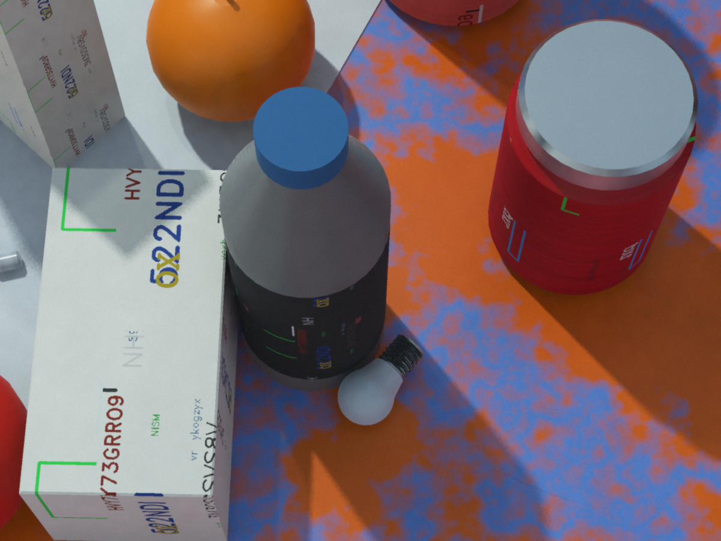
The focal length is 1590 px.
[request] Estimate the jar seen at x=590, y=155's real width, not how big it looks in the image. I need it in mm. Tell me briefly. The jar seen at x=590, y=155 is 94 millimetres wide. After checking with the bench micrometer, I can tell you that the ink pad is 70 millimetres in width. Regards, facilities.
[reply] 94 millimetres wide.
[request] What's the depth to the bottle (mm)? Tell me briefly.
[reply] The camera is 720 millimetres from the bottle.
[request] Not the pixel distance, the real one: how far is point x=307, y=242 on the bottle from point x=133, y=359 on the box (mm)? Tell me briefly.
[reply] 125 millimetres
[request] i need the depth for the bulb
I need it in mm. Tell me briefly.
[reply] It's 857 millimetres away.
